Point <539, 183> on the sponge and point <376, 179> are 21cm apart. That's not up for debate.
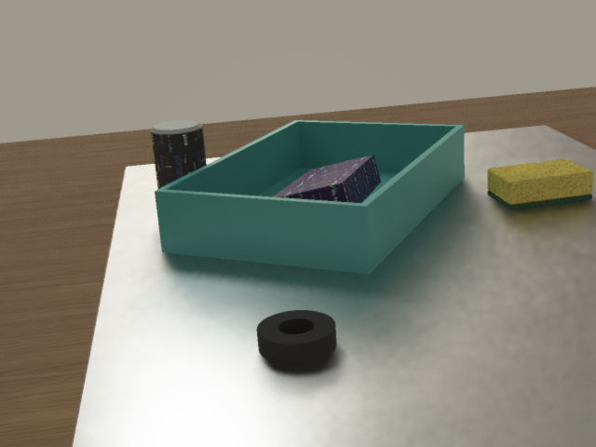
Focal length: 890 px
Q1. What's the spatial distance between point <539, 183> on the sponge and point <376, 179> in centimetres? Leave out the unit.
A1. 21

